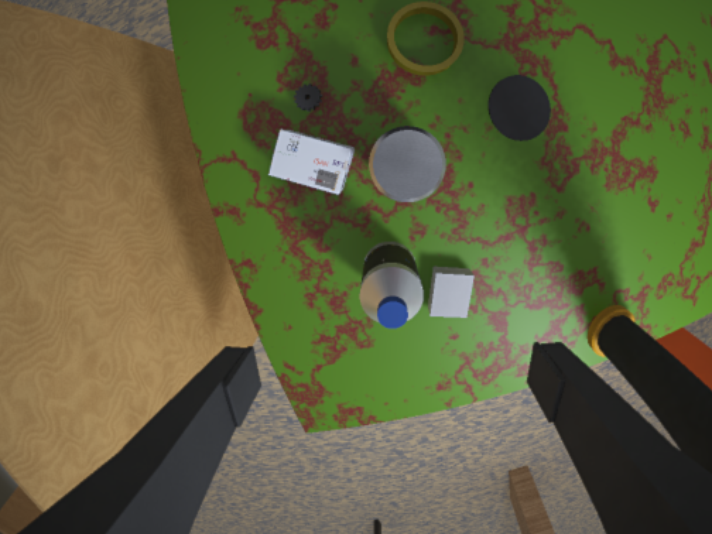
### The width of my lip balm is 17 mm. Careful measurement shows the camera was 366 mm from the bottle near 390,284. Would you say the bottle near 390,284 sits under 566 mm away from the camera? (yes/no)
yes

